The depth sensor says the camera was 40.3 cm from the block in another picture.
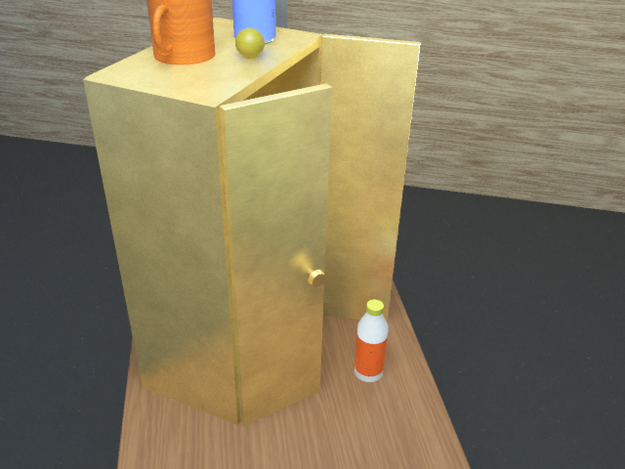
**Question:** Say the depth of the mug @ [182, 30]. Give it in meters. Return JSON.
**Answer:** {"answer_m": 0.87}

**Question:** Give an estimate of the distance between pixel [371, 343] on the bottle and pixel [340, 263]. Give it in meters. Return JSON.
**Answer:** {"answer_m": 0.194}

